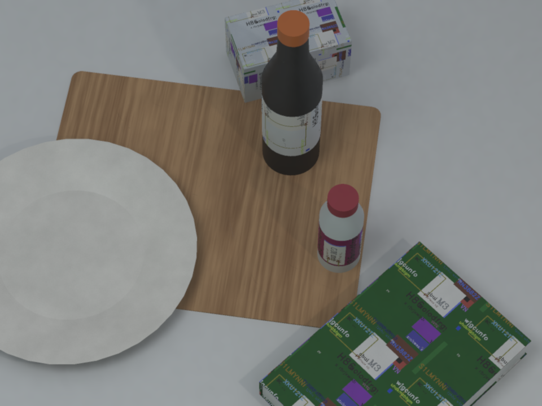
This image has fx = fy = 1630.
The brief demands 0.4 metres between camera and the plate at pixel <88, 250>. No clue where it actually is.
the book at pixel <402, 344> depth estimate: 1.6 metres
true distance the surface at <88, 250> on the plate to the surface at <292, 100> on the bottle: 0.3 metres
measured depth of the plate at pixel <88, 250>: 1.7 metres
